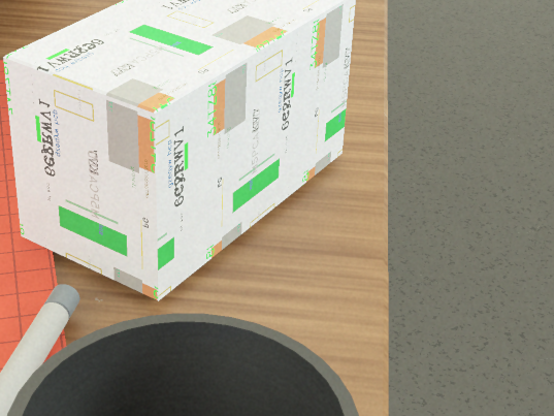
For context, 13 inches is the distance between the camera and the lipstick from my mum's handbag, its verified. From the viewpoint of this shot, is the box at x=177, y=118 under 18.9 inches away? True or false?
true

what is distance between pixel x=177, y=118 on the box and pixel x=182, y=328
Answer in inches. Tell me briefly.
They're about 4.3 inches apart.

